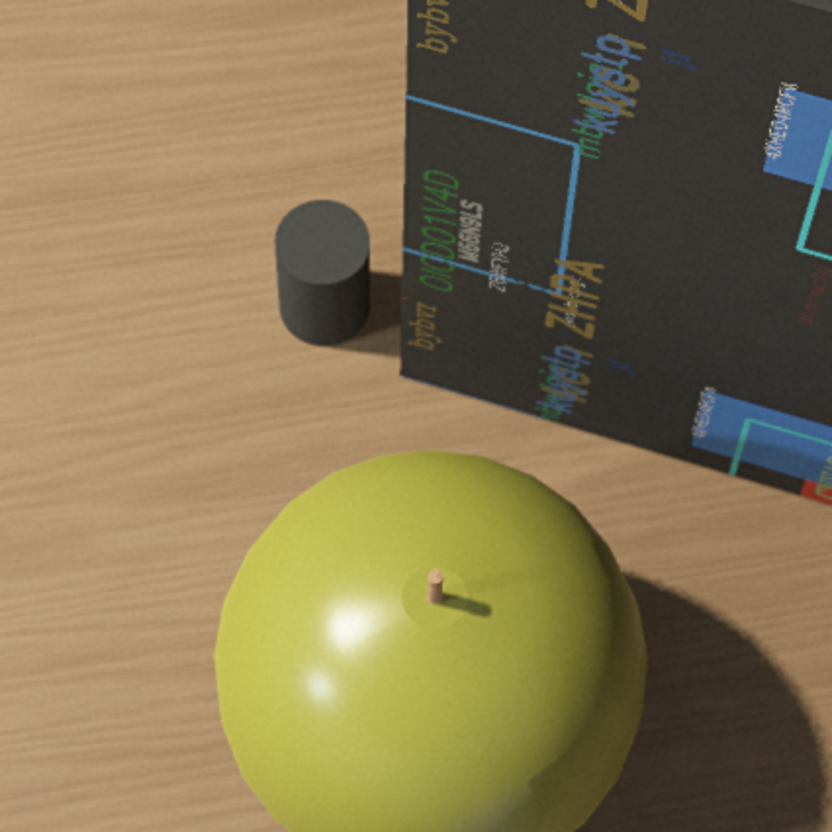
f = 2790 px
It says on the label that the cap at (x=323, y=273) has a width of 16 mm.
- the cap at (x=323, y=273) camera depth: 484 mm
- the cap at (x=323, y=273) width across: 16 mm
